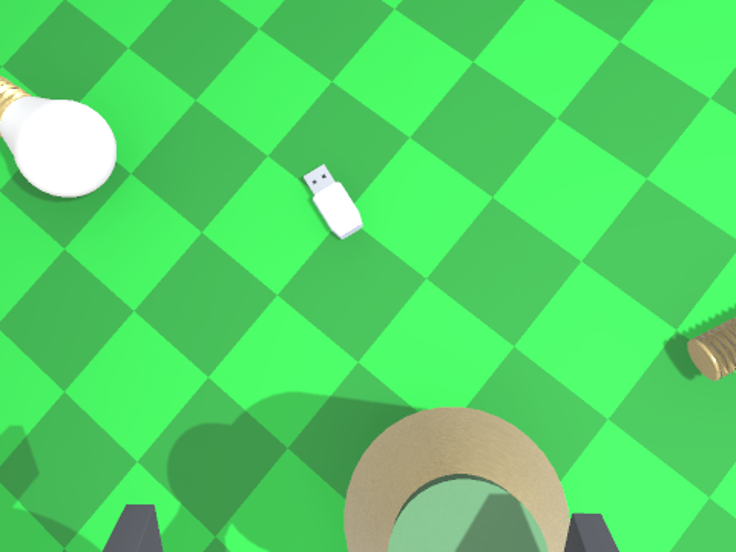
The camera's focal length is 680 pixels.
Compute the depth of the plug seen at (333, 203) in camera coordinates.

Relative to the camera, the plug seen at (333, 203) sits at a depth of 32.3 centimetres.

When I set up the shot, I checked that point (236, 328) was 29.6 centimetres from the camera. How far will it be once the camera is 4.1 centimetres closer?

It works out to 25.5 centimetres.

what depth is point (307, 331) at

Point (307, 331) has a depth from the camera of 29.3 centimetres.

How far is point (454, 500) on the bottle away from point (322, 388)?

Straight-line distance, point (454, 500) on the bottle to point (322, 388): 17.3 centimetres.

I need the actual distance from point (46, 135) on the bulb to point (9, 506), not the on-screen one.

The direct distance between point (46, 135) on the bulb and point (9, 506) works out to 16 centimetres.

